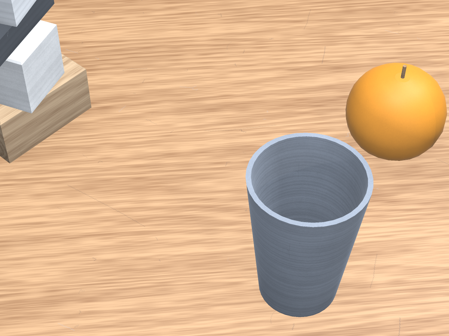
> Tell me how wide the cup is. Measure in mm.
65
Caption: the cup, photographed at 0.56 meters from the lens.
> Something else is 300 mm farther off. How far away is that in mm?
860
